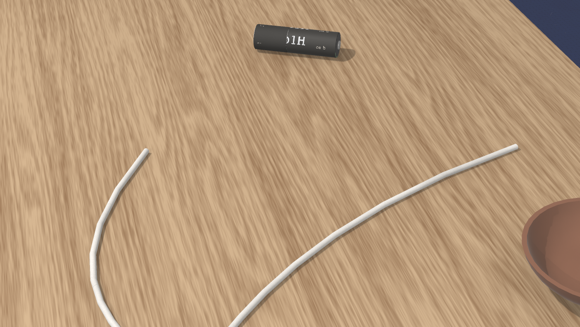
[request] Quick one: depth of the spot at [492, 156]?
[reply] about 26.8 inches
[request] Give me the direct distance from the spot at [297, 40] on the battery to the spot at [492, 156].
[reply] about 8 inches
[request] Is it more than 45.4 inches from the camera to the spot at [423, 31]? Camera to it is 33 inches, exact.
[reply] nope
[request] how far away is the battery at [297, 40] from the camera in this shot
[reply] about 31.4 inches
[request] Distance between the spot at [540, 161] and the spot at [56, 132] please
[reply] about 13.9 inches
